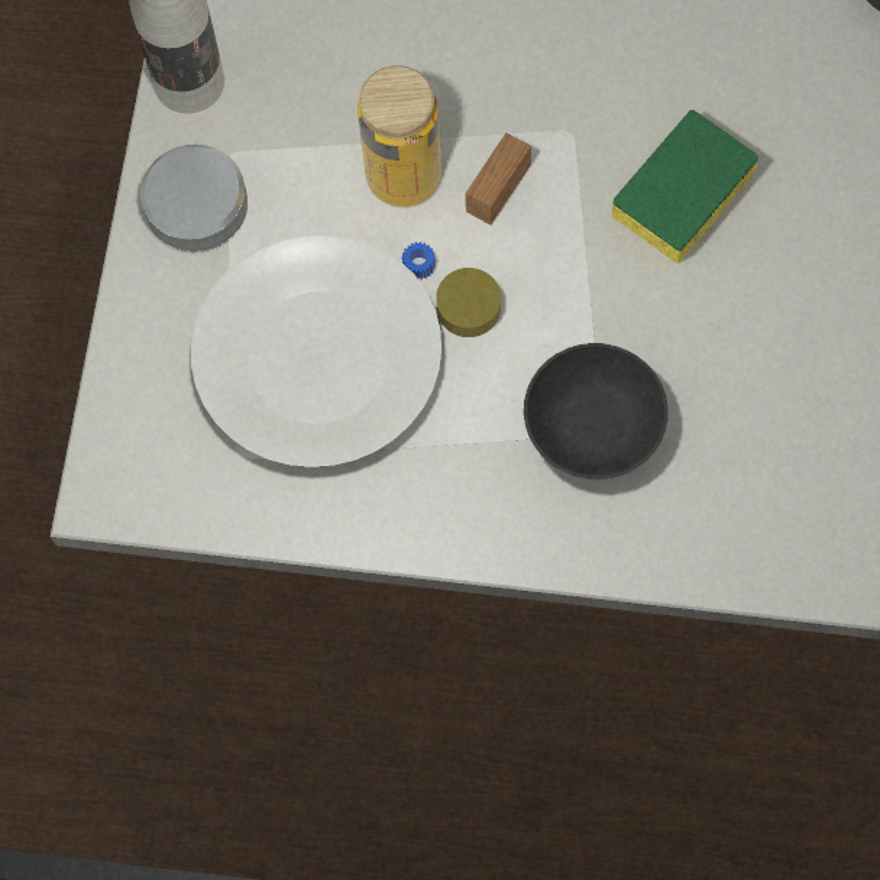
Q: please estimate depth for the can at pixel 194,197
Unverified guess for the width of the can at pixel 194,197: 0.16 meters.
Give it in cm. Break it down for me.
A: Physical size ~ 8.6 cm
Endpoints: (141, 198), (246, 198)
Size in pixels = 246 - 141 = 105 px
Focal length ~ 2350 px
Depth = focal length * physical size / size in pixels = 2350 * 8.6 / 105 = 192.5 cm
